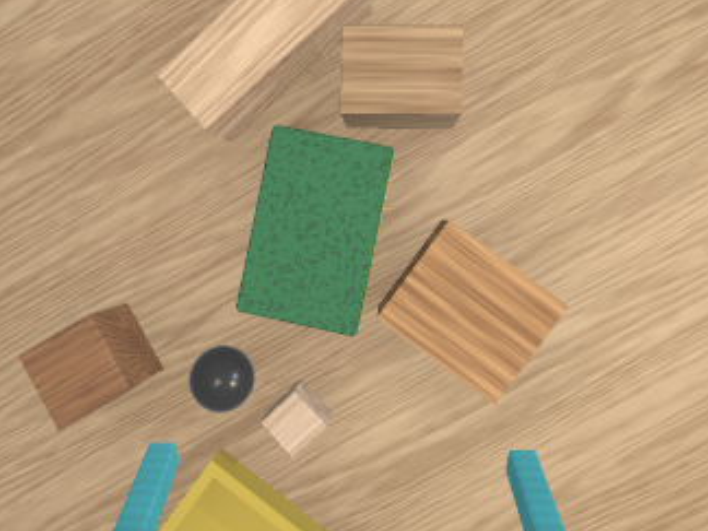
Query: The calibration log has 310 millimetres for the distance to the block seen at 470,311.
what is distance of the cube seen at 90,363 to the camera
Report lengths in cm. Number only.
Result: 32.5
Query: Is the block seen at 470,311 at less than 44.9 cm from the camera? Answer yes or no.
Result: yes
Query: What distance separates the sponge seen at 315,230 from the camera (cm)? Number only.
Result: 32
